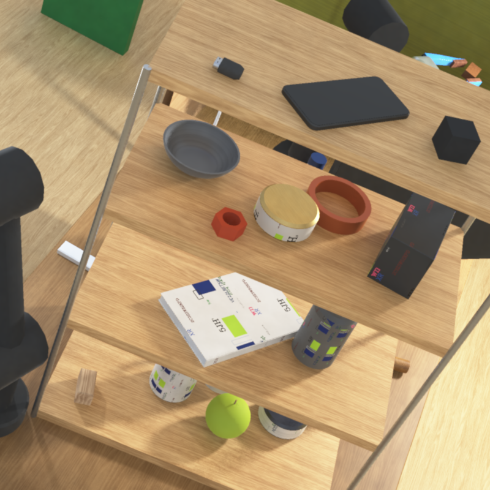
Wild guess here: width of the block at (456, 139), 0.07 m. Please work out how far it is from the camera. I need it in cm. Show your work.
Real size ≈ 5.5 cm
Edge pixels: (433, 135), (478, 144)
Apparent size = sqrt((478 - 433)^2 + (144 - 135)^2) = 46 px
Focal length ≈ 1060 px
Distance = focal length * real size / apparent size = 1060 * 5.5 / 46 = 126.7 cm
